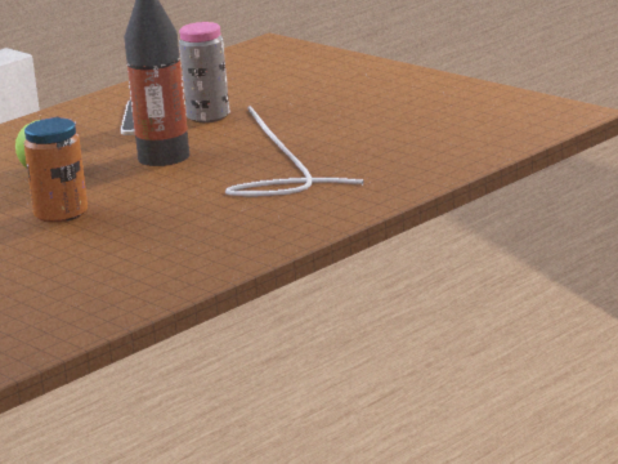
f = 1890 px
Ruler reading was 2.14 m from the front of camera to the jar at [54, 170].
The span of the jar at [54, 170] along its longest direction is 0.12 m.
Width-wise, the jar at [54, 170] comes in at 0.06 m.
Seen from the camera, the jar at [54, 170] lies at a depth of 2.14 m.
